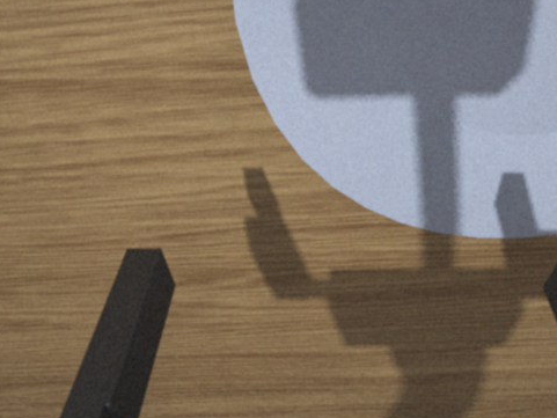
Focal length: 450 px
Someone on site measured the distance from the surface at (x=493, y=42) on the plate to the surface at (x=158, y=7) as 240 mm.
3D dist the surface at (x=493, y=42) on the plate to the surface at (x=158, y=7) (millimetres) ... 240
